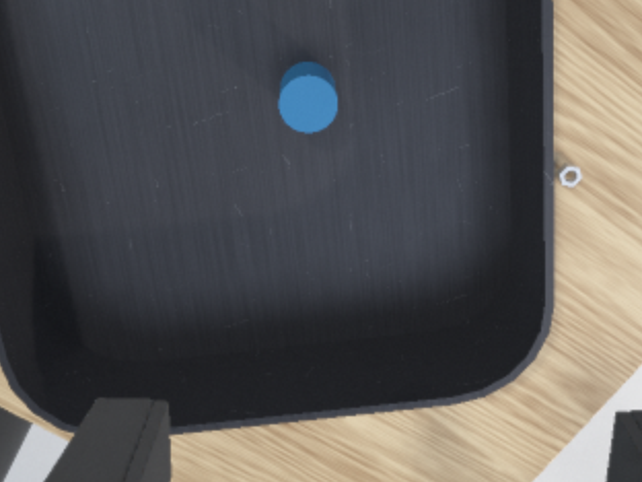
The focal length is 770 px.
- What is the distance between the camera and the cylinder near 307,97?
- The camera is 32 cm from the cylinder near 307,97.
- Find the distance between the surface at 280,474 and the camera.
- The surface at 280,474 sits about 44.1 cm away.
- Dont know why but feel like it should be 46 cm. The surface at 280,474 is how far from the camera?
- Close to 44.1 cm.
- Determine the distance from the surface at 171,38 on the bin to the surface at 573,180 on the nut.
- Straight line: 19.9 cm.
